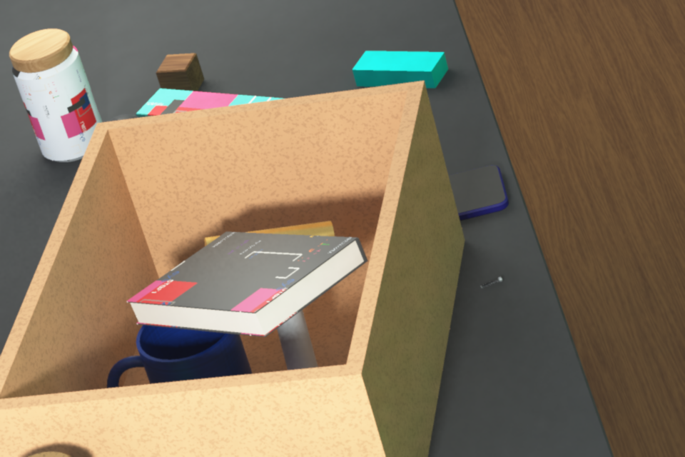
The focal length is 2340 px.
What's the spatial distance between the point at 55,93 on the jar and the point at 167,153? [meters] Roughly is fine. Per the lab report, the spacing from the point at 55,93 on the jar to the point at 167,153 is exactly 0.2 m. 0.2
